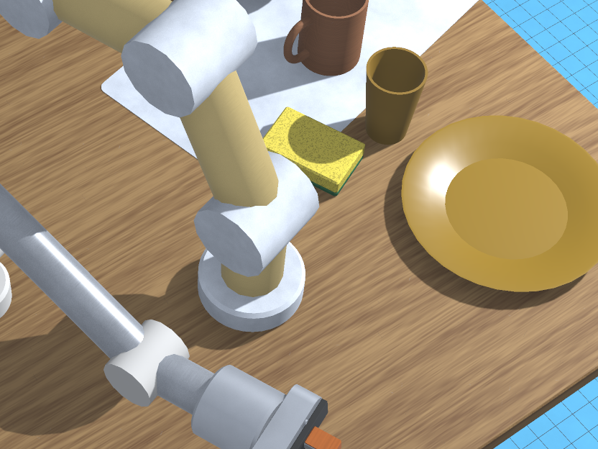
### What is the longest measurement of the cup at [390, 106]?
That's around 0.11 meters.

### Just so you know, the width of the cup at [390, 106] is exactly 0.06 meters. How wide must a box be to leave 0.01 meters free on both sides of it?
It works out to 0.08 meters.

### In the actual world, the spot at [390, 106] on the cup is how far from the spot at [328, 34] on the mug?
I get 0.13 meters.

